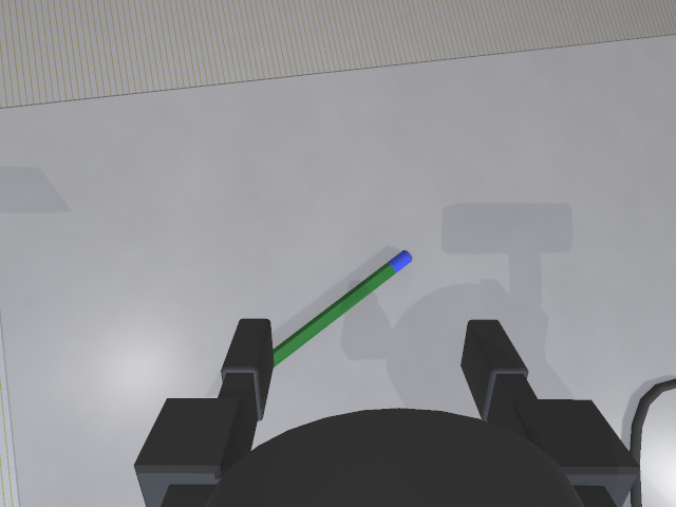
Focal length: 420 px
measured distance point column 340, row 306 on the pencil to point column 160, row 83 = 44.3in.
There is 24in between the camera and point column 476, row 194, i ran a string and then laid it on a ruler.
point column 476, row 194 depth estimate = 24in.
